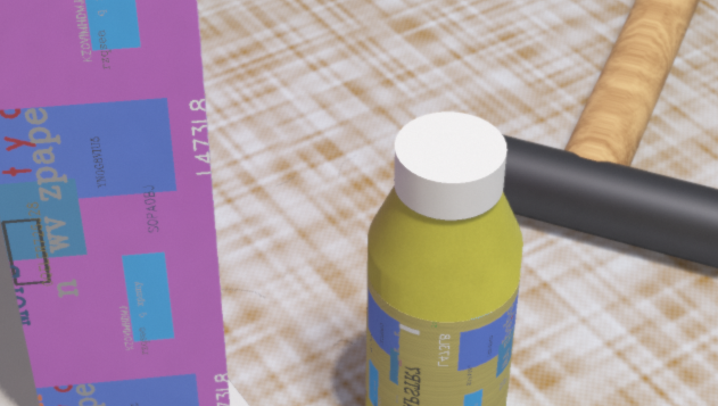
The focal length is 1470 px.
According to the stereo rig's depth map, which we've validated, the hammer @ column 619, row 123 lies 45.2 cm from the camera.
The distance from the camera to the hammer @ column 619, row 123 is 45.2 cm.
